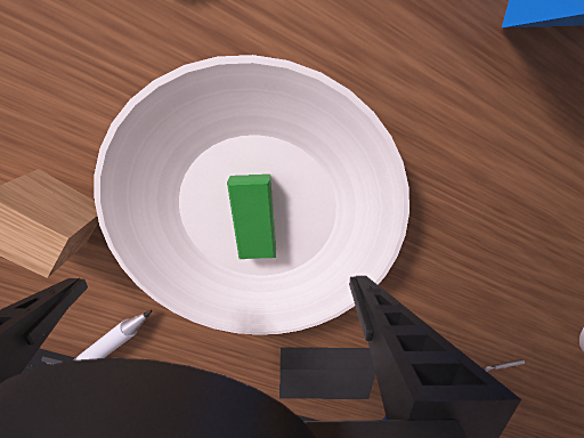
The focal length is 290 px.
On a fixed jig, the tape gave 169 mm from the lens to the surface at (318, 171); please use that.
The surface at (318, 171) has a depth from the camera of 169 mm.
